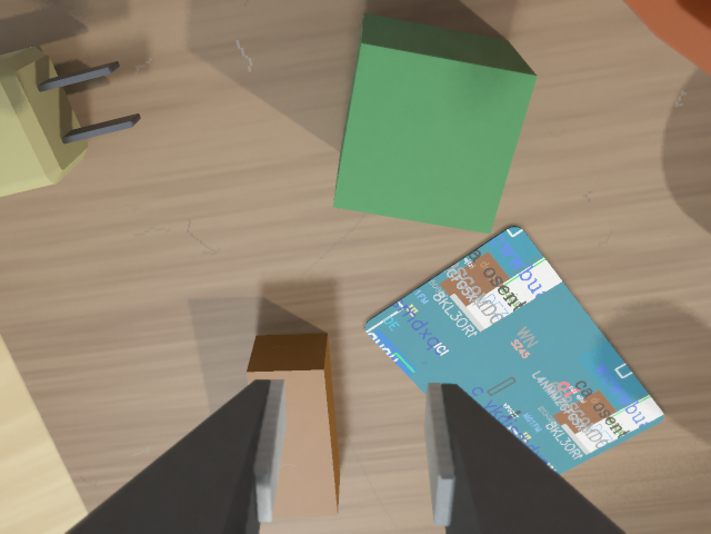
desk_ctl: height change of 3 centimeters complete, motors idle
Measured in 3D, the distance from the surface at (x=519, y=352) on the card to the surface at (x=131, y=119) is 12.5 centimeters.
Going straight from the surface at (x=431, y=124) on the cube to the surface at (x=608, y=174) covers 6.5 centimeters.
